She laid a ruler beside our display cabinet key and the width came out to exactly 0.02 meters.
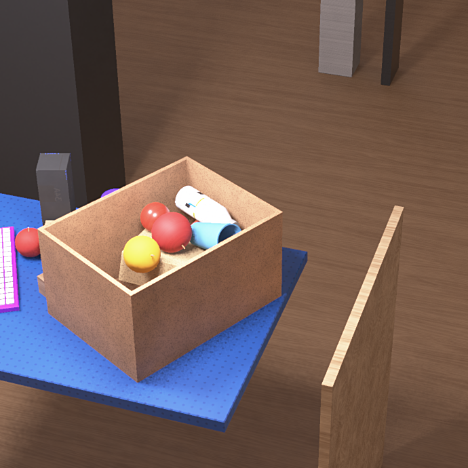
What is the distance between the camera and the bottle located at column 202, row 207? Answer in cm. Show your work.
Real size ~ 5.4 cm
Edge pixels: (200, 222), (214, 201)
Apparent size = sqrt((214 - 200)**2 + (222 - 201)**2) = 25 px
Focal length ~ 1210 px
Distance = focal length * real size / apparent size = 1210 * 5.4 / 25 = 261.4 cm
